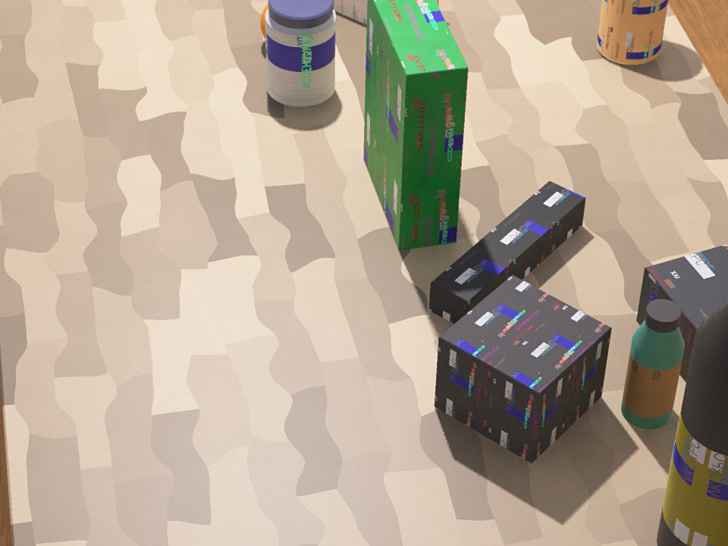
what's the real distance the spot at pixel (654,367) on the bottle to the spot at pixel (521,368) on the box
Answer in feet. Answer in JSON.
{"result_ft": 0.4}
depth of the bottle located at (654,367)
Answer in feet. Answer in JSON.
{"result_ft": 5.3}
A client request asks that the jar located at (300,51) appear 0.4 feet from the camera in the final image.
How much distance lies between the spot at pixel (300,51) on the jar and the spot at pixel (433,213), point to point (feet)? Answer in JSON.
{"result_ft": 0.9}
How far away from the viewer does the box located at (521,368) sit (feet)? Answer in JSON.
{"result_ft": 5.2}
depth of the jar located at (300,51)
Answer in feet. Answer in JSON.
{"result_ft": 6.5}
